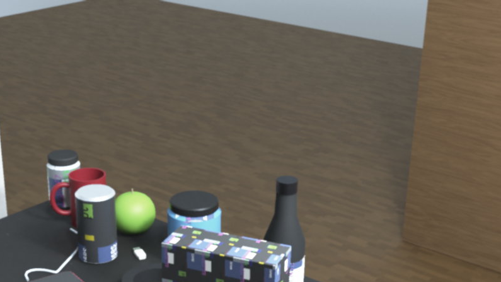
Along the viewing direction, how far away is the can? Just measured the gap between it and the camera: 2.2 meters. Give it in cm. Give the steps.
Depth = 220.0 cm (from the question)
Answer: 220.0 cm
